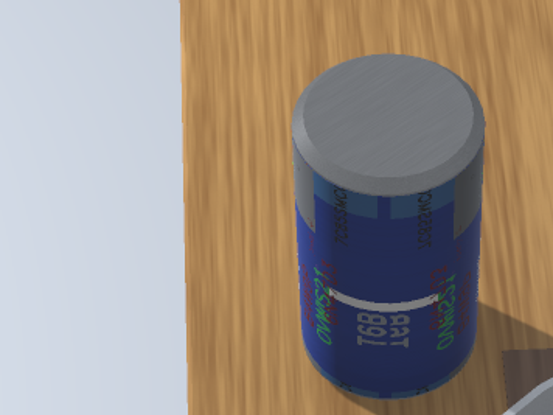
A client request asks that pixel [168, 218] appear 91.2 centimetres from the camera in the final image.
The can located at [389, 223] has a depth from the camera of 80.7 centimetres.
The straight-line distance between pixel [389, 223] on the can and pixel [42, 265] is 133.7 centimetres.
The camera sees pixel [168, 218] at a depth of 215.1 centimetres.
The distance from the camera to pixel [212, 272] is 93.1 centimetres.
